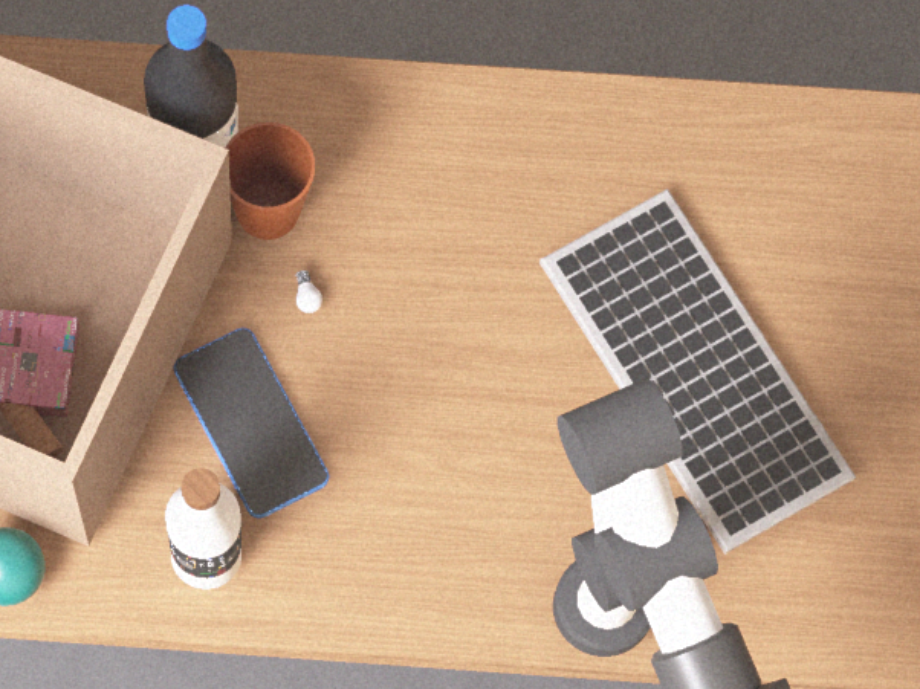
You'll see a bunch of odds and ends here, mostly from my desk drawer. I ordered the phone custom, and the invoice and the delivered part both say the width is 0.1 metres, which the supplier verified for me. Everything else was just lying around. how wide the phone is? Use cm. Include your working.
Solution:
True span = 10.0 cm (as stated)
No estimate is needed, so the answer is 10.0 cm.
